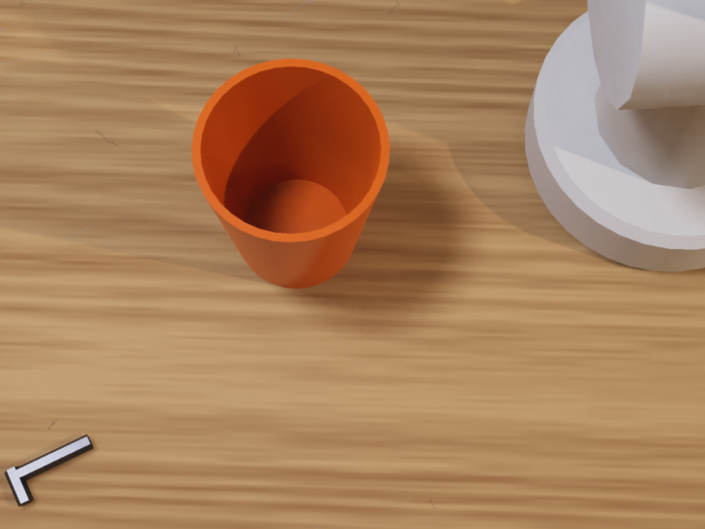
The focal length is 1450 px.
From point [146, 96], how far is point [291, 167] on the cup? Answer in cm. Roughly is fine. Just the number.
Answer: 7
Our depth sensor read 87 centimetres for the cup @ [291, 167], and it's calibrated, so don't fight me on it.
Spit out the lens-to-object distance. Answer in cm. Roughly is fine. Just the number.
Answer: 87
